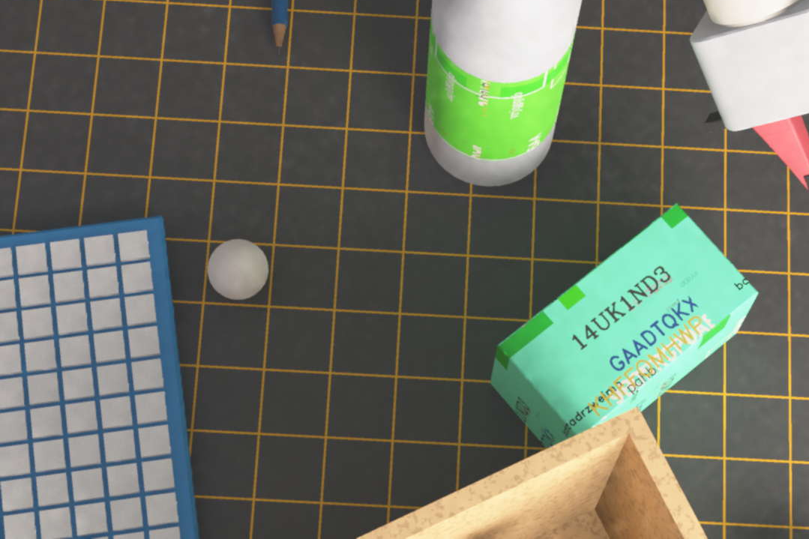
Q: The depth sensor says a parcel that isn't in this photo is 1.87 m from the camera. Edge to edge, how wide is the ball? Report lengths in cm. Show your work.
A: Depth ≈ 121.7 cm
Edges: (216, 290), (258, 248)
Size in the image = √((258 - 216)² + (290 - 248)²) = 59 px
Focal length ≈ 2190 px
Real size = depth × size in the image / focal length = 121.7 × 59 / 2190 = 3.3 cm
